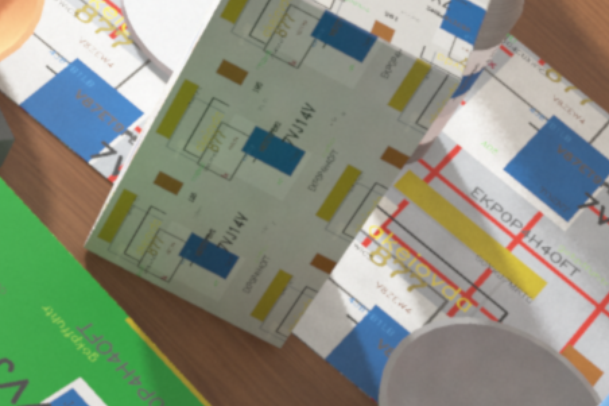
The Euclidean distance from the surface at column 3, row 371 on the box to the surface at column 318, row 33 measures 0.17 m.
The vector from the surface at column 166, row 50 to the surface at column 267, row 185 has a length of 0.152 m.
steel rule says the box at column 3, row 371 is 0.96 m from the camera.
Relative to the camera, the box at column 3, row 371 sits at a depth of 0.96 m.
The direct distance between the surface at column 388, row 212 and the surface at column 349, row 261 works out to 0.037 m.
